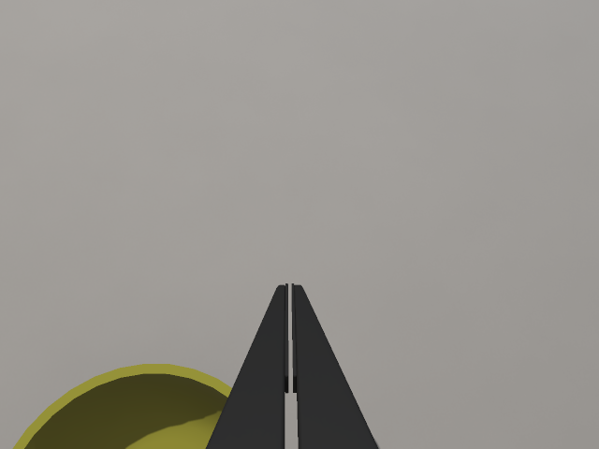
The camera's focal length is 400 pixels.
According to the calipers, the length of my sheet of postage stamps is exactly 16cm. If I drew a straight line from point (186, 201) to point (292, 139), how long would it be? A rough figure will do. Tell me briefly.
Going straight from point (186, 201) to point (292, 139) covers 5cm.
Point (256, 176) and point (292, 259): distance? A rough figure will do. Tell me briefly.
The segment joining point (256, 176) and point (292, 259) has a length of 4cm.
